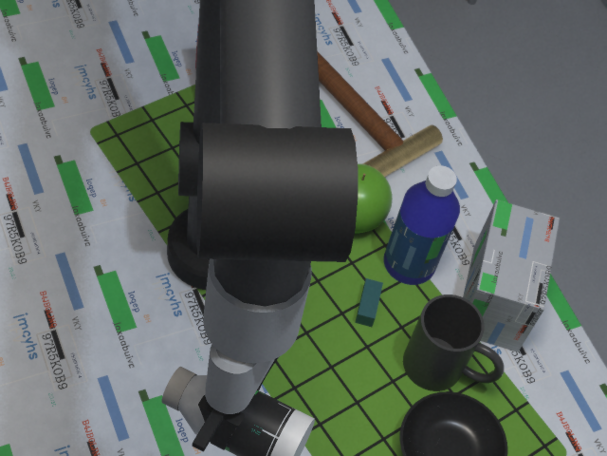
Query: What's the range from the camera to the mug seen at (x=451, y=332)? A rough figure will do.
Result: 48 inches
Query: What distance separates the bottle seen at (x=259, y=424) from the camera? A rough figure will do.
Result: 31 inches
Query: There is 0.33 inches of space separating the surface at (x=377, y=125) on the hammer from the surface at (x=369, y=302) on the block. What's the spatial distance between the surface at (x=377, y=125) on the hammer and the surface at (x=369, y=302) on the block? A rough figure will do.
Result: That 0.33 inches doesn't fit this picture. I'd estimate 10 inches.
